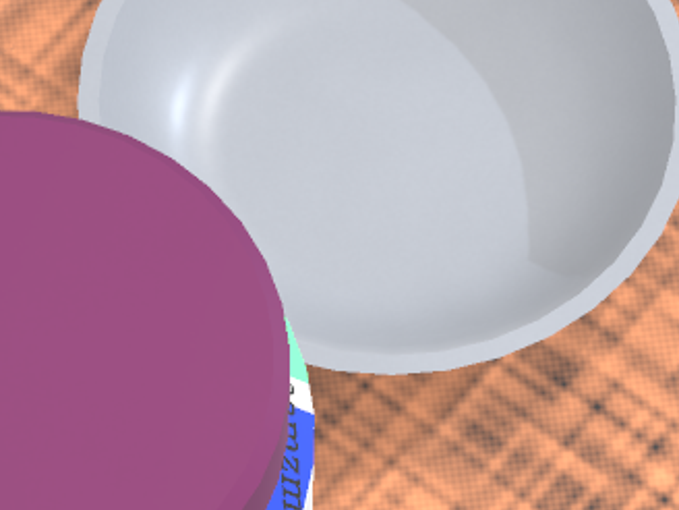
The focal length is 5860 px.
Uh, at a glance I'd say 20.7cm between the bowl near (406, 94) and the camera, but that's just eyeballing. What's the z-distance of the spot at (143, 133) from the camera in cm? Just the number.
84.1

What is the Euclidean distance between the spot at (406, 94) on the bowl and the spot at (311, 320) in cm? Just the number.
4.1

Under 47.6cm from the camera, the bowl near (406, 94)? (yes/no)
no

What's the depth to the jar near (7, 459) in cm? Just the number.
69.6

